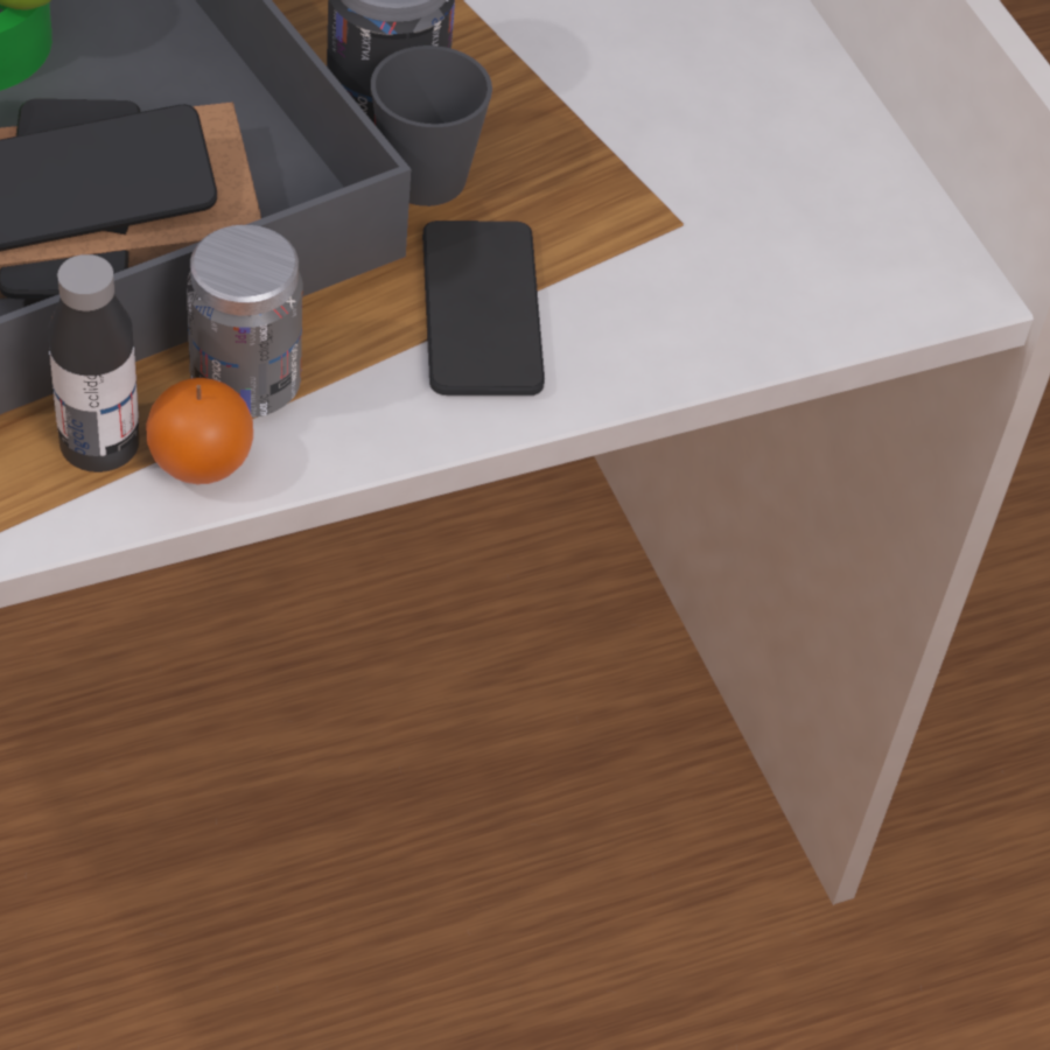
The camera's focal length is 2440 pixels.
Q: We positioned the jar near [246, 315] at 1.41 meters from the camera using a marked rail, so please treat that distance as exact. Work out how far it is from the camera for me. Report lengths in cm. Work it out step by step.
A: Depth = 141.0 cm (given)
So the depth is 141.0 cm.
